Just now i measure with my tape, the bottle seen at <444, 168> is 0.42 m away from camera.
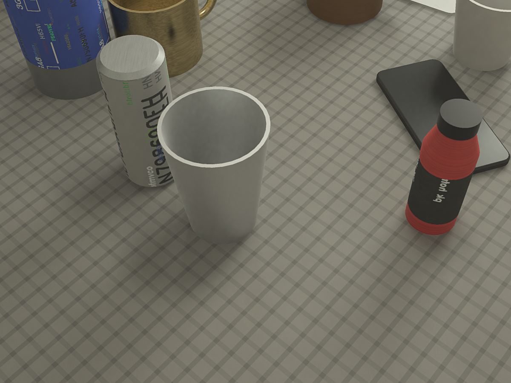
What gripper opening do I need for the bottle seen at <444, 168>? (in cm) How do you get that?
Distance from the camera ≈ 42.0 cm (your figure)
Opposite edges: (418, 157), (471, 175)
Span in the image = √((471 - 418)² + (175 - 157)²) = 56 px
Focal length ≈ 660 px
Physical span = distance from the camera × span in the image / focal length = 42.0 × 56 / 660 = 3.6 cm
